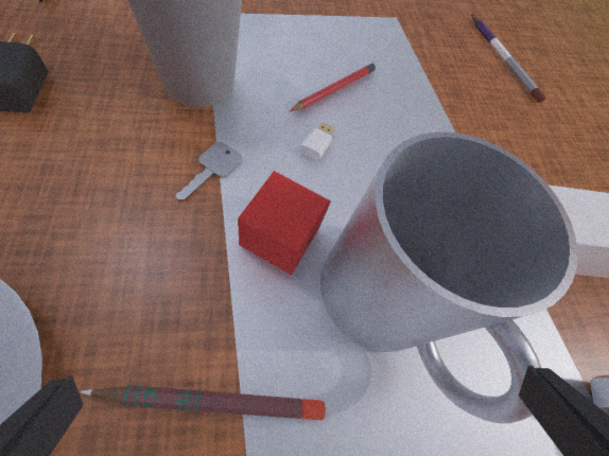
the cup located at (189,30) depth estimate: 20 cm.
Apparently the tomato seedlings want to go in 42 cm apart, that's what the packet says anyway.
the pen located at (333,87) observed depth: 28.9 cm.
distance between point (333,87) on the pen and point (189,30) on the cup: 13.2 cm.
